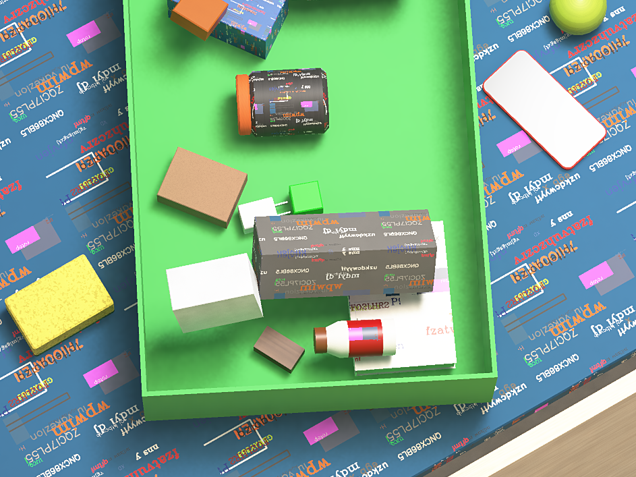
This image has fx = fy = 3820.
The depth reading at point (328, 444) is 440 cm.
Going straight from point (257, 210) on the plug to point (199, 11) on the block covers 24 cm.
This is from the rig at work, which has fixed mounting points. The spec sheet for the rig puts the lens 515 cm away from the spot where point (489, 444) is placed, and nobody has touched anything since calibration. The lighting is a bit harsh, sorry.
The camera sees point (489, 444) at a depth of 515 cm.
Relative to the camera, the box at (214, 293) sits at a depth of 427 cm.
